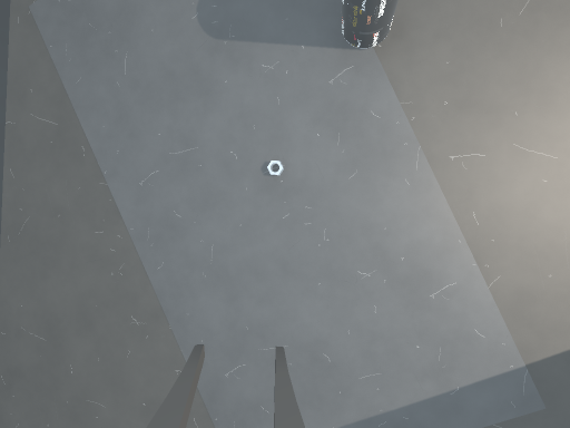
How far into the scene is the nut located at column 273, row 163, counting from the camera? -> 37.1 cm
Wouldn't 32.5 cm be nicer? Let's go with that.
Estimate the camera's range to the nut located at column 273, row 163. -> 37.1 cm
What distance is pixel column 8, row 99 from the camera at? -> 44 cm
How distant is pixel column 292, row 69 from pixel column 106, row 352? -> 43.4 cm
